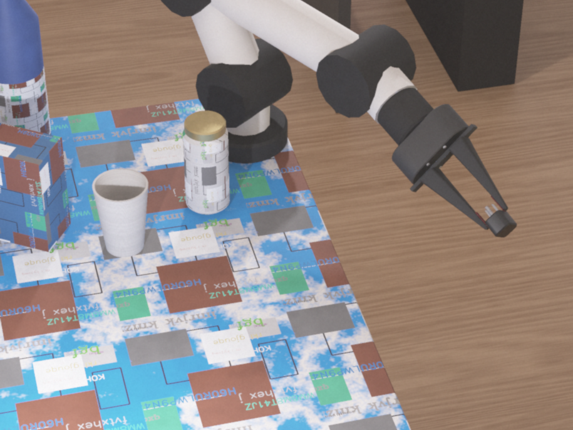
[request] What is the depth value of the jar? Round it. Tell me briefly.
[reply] I'd say 2.3 meters.
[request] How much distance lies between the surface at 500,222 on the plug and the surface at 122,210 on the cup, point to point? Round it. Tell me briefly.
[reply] Straight line: 0.5 meters.
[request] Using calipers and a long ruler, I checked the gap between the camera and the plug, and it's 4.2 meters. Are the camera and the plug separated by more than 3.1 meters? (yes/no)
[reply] Yes.
